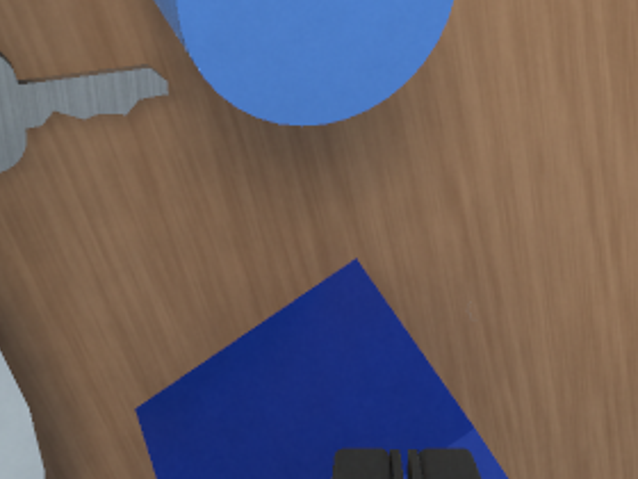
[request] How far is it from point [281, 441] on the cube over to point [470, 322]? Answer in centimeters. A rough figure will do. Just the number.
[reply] 7
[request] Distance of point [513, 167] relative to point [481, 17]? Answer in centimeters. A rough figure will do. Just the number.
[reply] 4
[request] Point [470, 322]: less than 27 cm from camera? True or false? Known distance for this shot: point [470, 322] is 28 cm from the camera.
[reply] false
